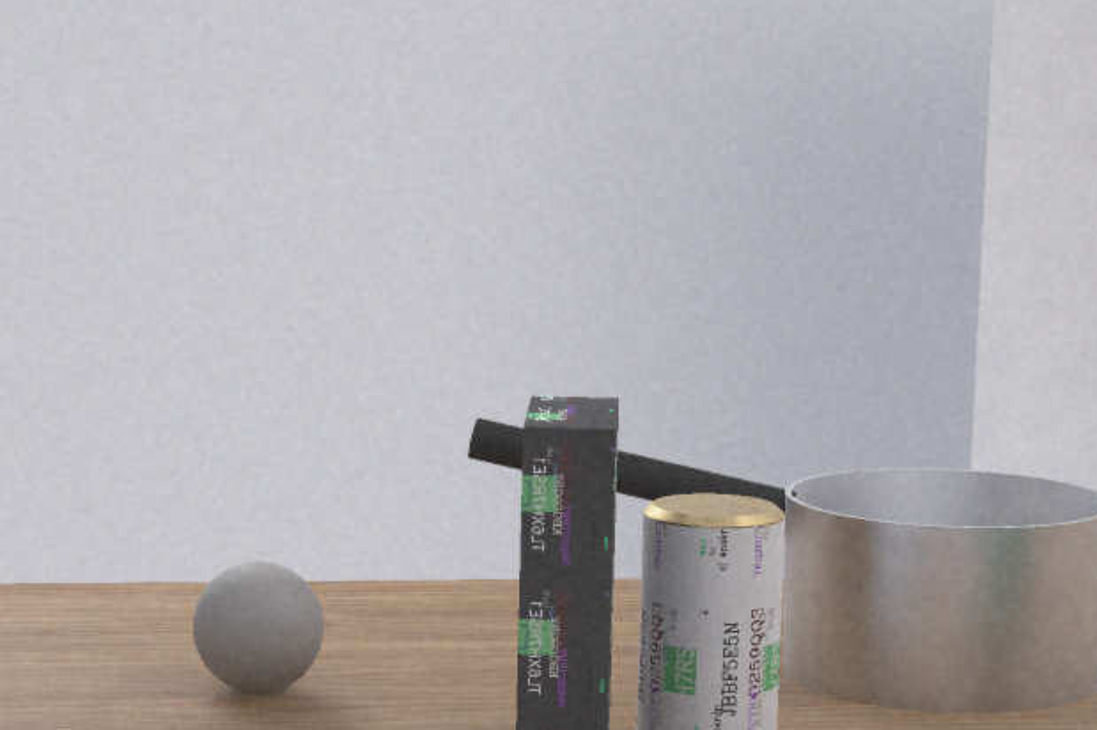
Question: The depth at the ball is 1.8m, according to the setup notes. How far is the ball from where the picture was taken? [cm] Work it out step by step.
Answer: Depth = 180.0 cm (as stated)
There's nothing to calculate: the depth is 180.0 cm.
